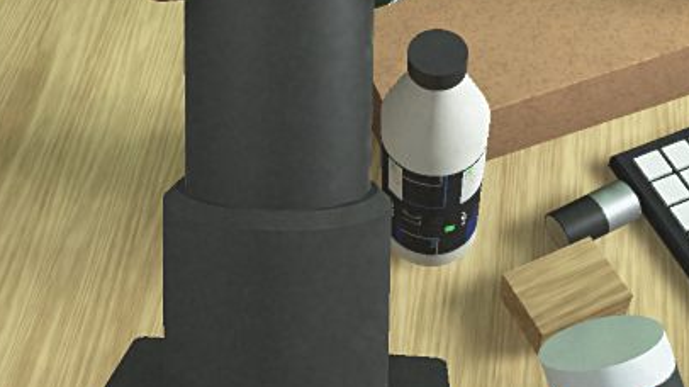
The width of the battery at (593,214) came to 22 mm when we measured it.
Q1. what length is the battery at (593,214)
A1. 49 mm

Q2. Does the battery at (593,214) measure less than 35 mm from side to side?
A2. yes

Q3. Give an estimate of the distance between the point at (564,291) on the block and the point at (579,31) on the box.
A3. 152 mm

